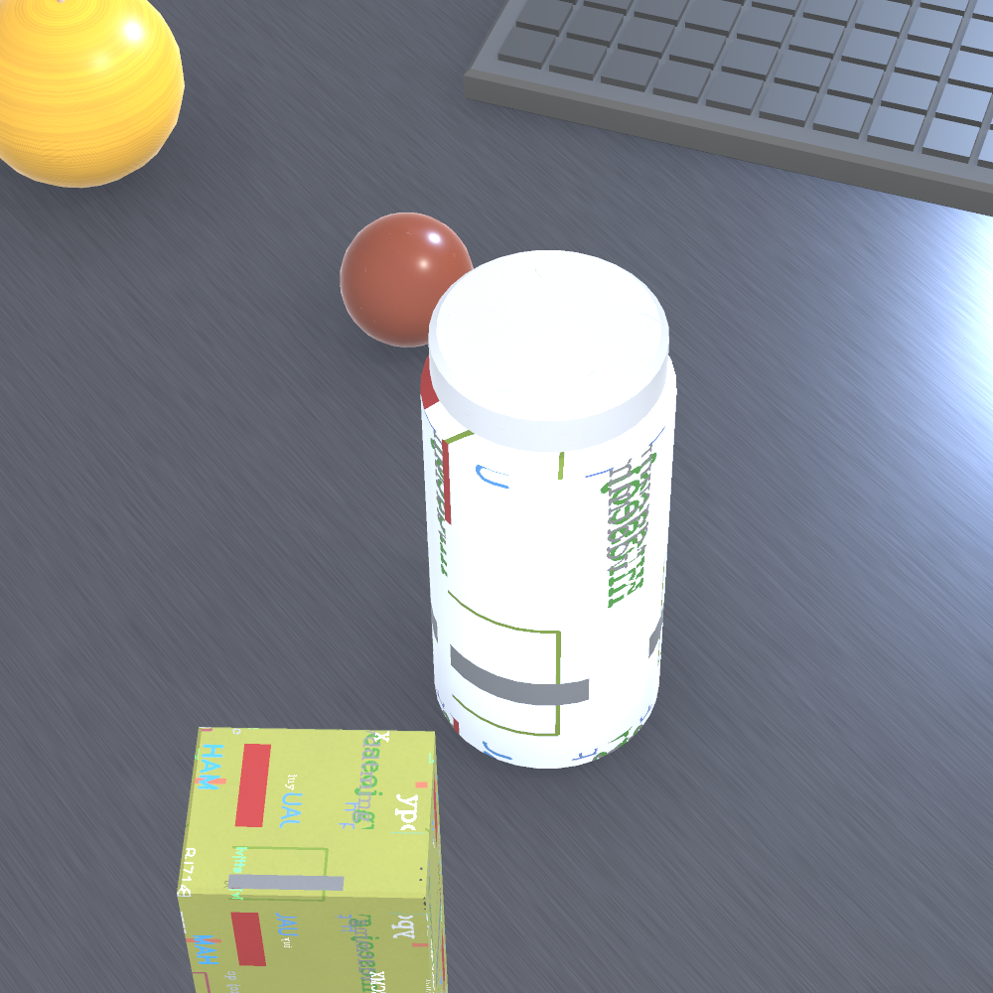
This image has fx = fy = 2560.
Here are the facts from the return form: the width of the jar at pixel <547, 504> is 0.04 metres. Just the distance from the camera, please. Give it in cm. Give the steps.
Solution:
True size ≈ 4.0 cm, as given
Edge pixels: (426, 509), (668, 509)
Size in pixels = 668 - 426 = 242 px
Distance = focal length × true size / size in pixels = 2560 × 4.0 / 242 = 42.3 cm
